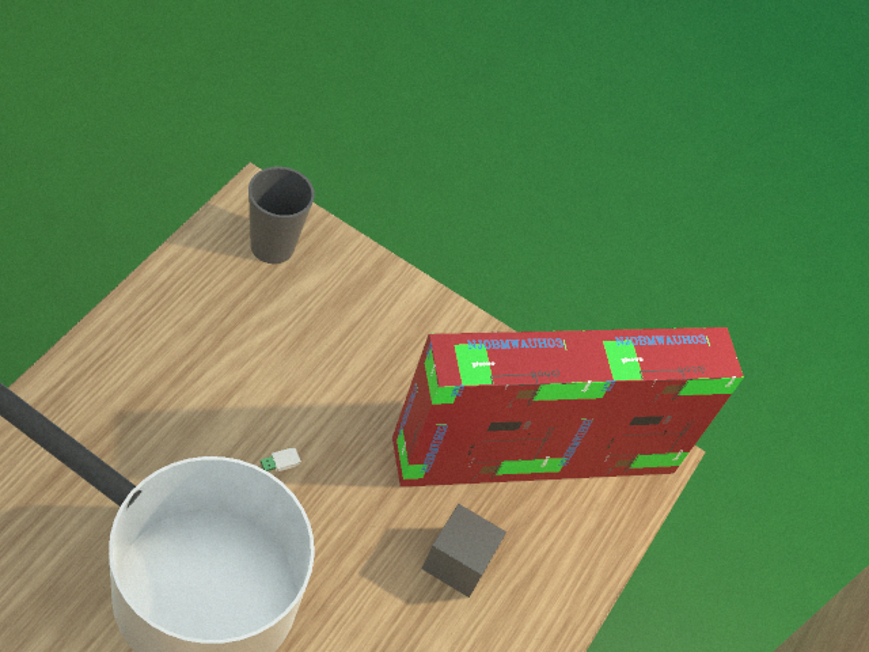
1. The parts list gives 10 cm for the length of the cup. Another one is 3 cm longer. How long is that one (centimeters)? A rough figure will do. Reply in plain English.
It works out to 13 cm.
